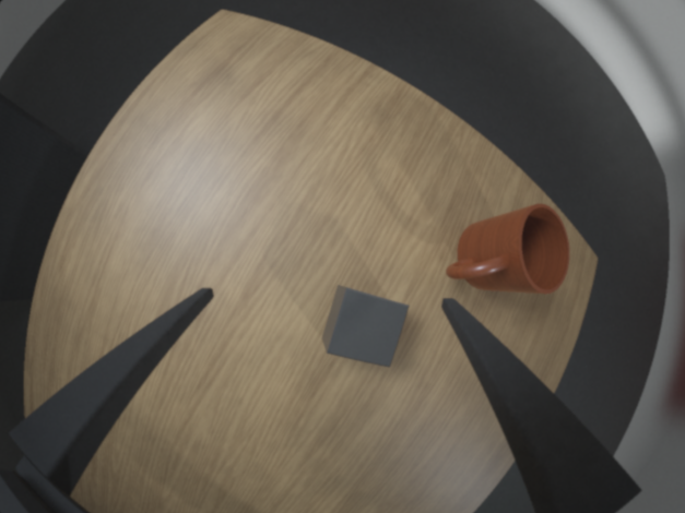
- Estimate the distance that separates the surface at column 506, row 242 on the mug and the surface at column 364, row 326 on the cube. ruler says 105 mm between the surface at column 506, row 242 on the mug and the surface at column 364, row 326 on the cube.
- 105 mm
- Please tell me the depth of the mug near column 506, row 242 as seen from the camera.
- 149 mm
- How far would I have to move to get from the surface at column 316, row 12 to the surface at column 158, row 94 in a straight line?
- 1414 mm
